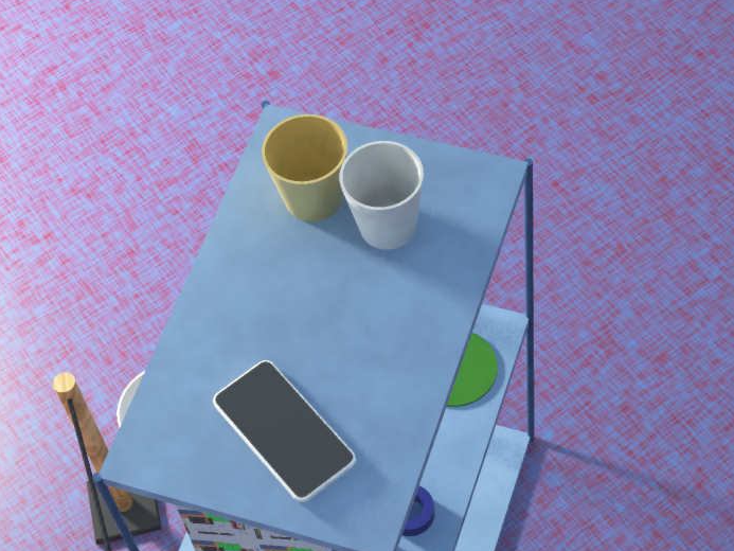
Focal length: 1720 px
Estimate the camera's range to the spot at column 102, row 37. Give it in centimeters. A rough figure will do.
279 cm

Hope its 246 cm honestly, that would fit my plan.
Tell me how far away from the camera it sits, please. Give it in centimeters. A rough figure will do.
279 cm

